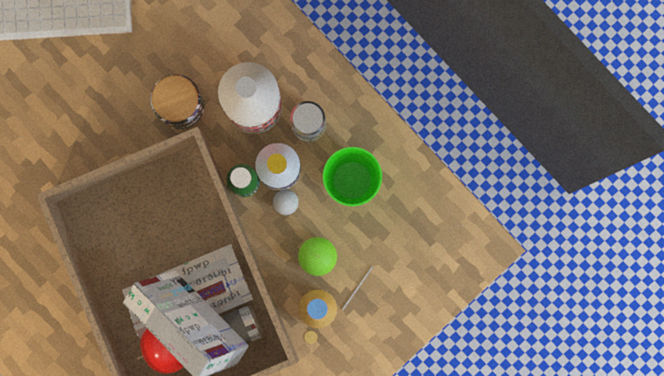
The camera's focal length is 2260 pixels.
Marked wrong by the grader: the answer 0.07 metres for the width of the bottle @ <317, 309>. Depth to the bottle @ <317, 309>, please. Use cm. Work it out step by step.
Real span ≈ 5.6 cm
Edge pixels: (298, 309), (336, 309)
Apparent span = 336 − 298 = 38 px
Distance = focal length × real span ÷ apparent span = 2260 × 5.6 ÷ 38 = 333.1 cm
